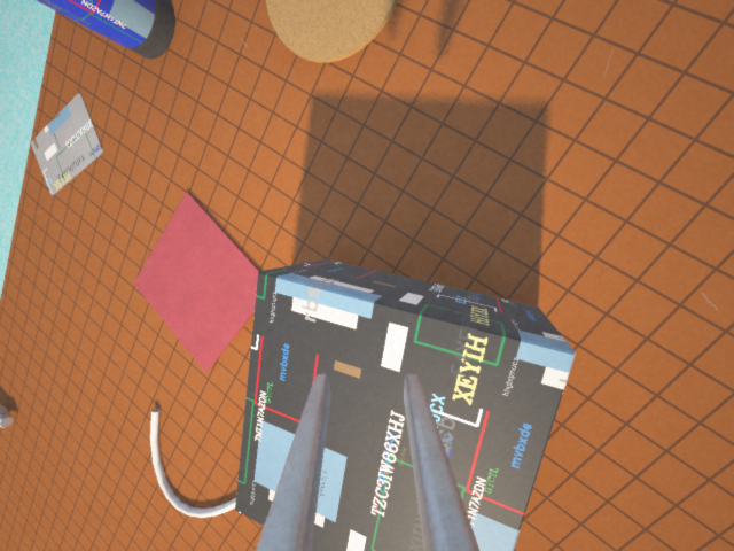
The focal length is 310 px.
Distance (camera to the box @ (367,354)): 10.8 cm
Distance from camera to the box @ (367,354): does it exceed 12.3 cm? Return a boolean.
false

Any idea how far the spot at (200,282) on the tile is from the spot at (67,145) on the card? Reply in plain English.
I get 15.7 cm.

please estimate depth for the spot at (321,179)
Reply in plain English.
16.9 cm from the camera.

